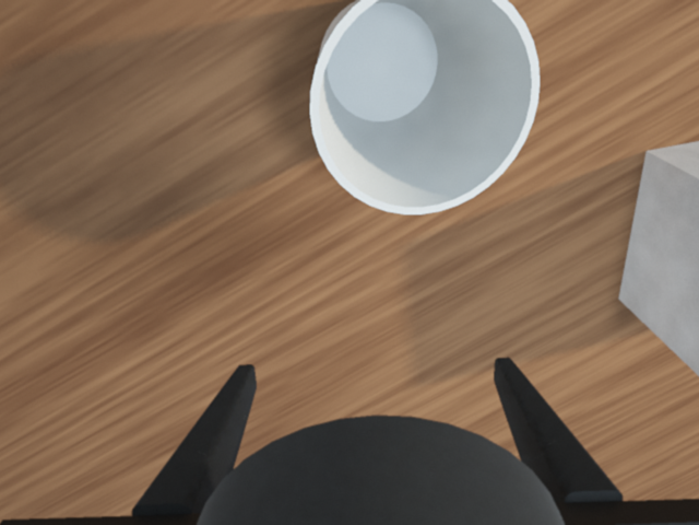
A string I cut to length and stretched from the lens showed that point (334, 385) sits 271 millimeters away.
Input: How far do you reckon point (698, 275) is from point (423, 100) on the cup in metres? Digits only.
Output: 0.135
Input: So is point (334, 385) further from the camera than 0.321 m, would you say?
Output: Nope.
